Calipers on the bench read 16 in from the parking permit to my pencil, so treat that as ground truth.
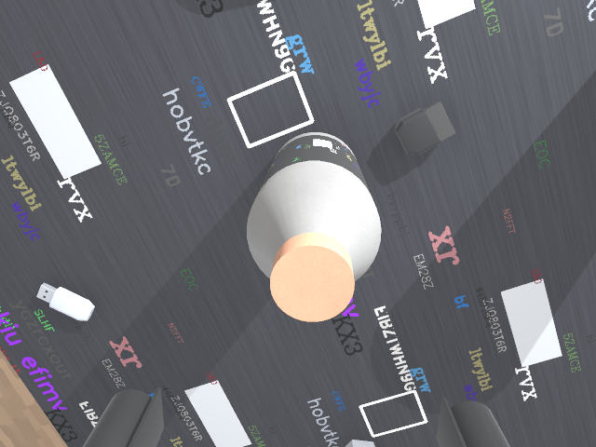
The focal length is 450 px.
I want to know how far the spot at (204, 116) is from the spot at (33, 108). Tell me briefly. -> Estimated: 5 in.
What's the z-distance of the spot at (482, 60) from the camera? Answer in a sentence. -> Its depth is about 11 in.
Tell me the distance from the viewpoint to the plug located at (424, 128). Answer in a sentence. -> It's about 11 in away.
